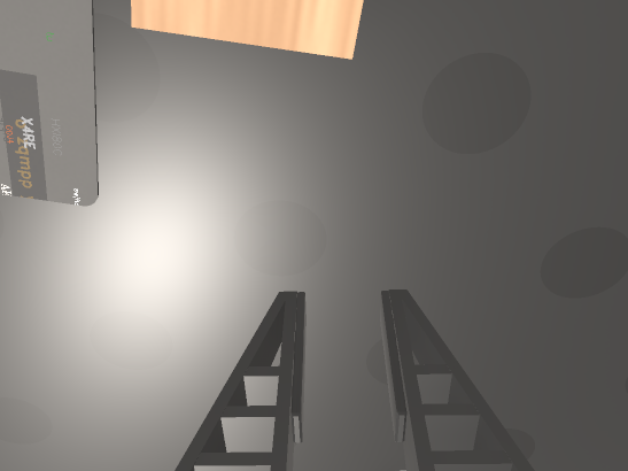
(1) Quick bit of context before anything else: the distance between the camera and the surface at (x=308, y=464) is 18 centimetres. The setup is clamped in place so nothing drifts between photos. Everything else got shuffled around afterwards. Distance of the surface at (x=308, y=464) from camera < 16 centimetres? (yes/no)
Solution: no
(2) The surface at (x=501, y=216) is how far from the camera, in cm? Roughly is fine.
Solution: The z-distance from the camera to the surface at (x=501, y=216) is 13 centimetres.
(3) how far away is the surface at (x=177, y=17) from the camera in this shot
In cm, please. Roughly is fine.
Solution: The distance between the lens and the surface at (x=177, y=17) is 9 centimetres.
